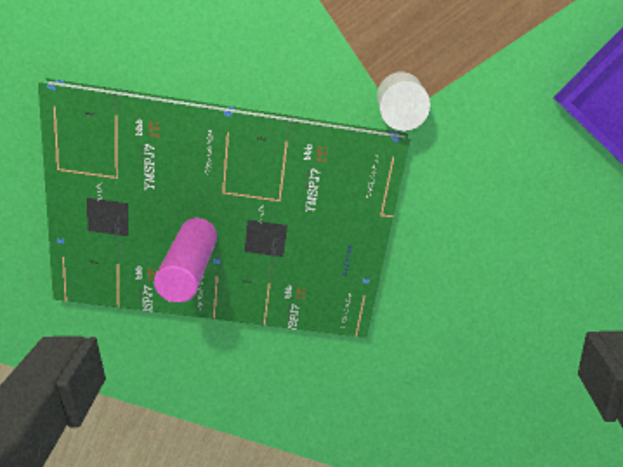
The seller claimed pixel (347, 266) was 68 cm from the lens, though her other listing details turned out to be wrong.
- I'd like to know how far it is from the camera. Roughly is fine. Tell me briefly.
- Estimated at 41 cm.
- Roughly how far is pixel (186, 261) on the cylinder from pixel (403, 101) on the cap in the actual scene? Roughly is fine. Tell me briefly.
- 16 cm
